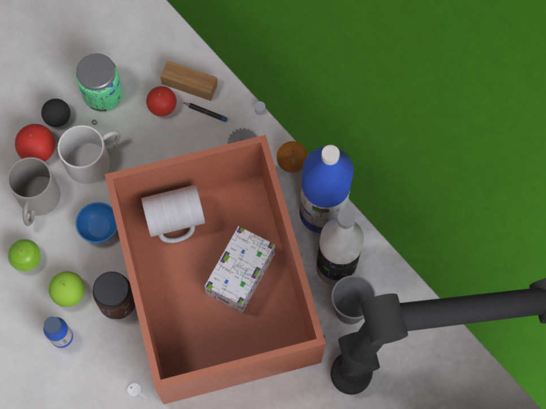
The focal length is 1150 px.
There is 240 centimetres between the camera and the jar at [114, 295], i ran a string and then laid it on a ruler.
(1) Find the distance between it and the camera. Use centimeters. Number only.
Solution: 240
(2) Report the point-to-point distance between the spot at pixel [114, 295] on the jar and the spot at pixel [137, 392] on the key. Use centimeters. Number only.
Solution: 22
